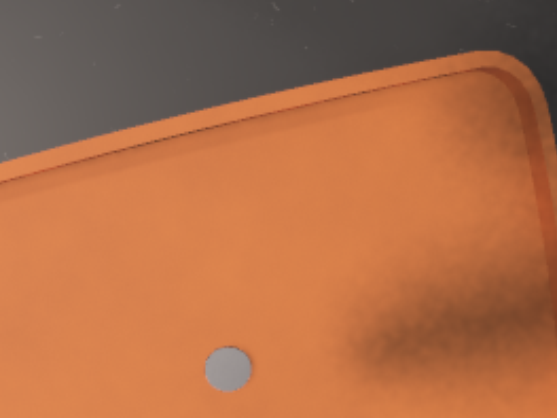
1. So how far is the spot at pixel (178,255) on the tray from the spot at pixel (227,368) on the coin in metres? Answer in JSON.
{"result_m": 0.051}
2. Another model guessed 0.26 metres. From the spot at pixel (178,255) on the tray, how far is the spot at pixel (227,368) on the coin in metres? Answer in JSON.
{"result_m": 0.051}
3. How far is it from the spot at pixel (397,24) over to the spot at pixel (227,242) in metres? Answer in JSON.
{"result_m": 0.117}
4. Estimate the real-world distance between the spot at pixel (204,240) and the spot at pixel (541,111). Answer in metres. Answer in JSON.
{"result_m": 0.152}
